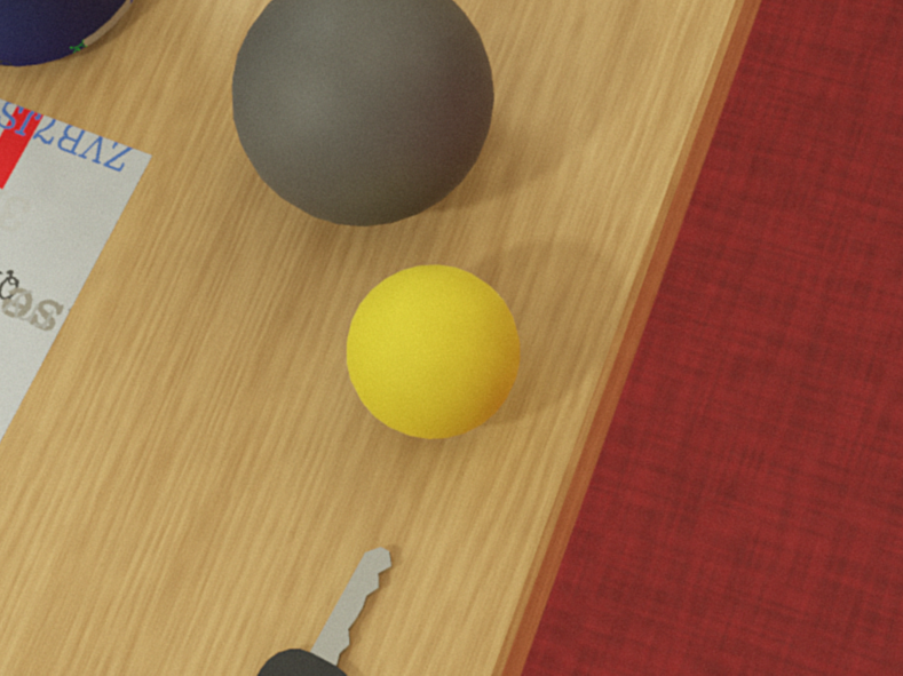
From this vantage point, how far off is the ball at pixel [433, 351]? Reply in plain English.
In camera coordinates, the ball at pixel [433, 351] has a depth of 20 in.
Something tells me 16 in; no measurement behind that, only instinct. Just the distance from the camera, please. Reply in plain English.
The scene depth at the ball at pixel [433, 351] is 20 in.
